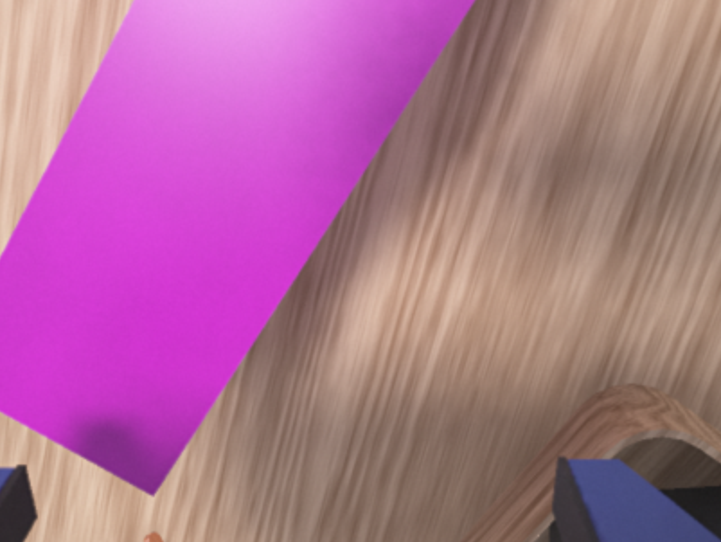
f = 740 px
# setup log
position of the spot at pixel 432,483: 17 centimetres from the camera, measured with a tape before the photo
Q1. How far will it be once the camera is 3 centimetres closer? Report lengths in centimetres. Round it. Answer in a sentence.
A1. That comes to 14 centimetres.

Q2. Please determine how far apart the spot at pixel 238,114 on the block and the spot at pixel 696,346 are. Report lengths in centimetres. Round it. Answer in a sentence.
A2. It comes to 11 centimetres.

